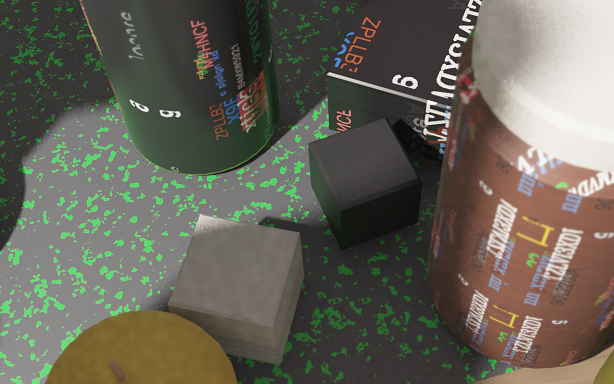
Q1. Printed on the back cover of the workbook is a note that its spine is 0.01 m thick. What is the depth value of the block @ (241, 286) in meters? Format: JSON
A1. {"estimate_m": 0.281}

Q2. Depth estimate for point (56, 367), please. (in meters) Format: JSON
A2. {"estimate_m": 0.256}

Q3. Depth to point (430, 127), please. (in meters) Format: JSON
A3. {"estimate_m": 0.331}

